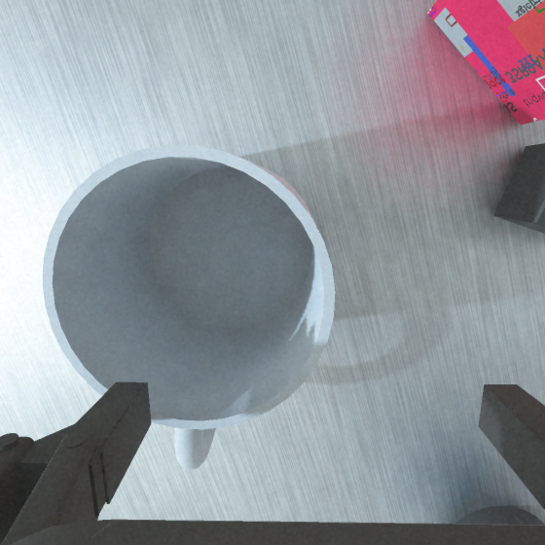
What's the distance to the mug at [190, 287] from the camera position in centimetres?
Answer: 19.2
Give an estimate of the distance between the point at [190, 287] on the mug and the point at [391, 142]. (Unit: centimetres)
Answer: 11.6
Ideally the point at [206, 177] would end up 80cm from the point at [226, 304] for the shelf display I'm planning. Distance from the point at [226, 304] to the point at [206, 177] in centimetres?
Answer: 6.1
